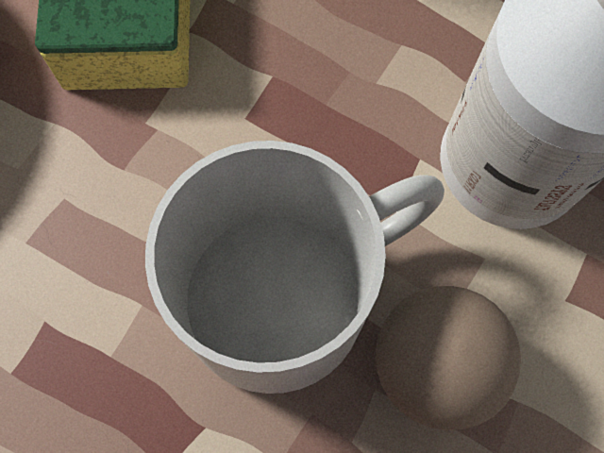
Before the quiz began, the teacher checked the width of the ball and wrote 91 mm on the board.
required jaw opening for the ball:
91 mm
